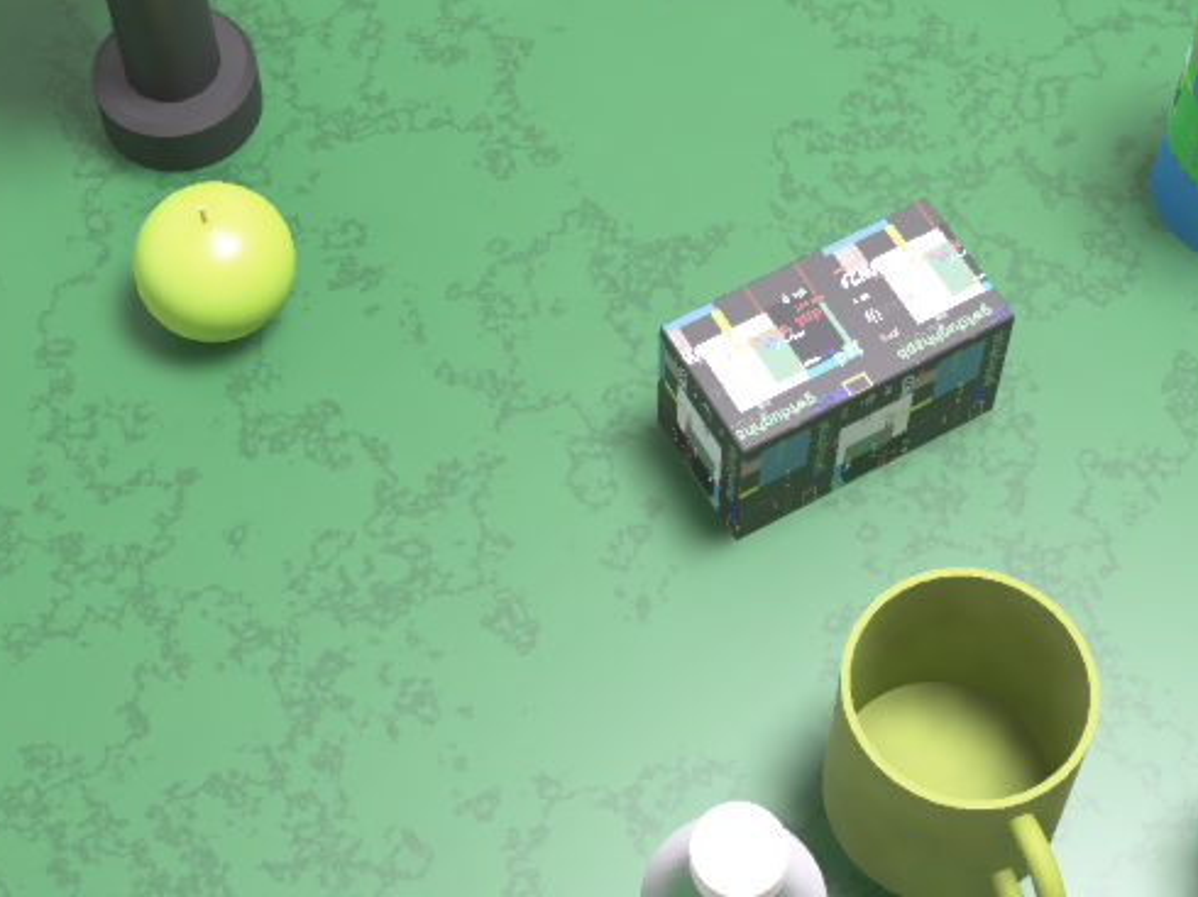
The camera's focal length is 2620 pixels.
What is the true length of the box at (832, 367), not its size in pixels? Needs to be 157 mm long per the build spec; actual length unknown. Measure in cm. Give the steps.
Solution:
Distance from the camera ≈ 103.2 cm
Edge pixels: (676, 445), (989, 284)
Size in the image = √((989 − 676)² + (445 − 284)²) = 352 px
Actual size = distance from the camera × size in the image ÷ focal length = 103.2 × 352 ÷ 2620 = 13.9 cm
